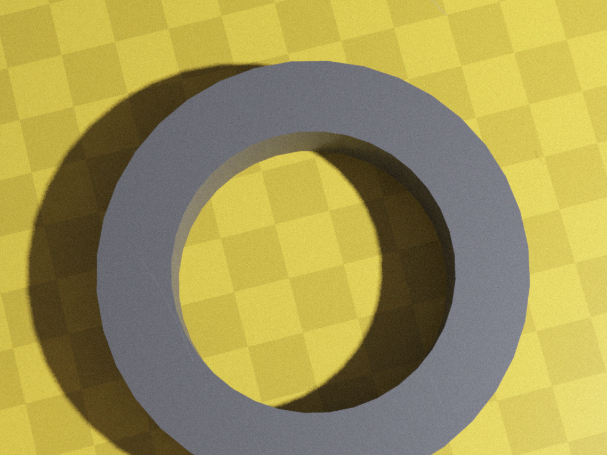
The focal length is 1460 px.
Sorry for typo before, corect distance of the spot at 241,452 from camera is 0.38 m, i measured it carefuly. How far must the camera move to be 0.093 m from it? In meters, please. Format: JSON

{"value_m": 0.287}

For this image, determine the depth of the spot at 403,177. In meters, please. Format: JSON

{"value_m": 0.407}

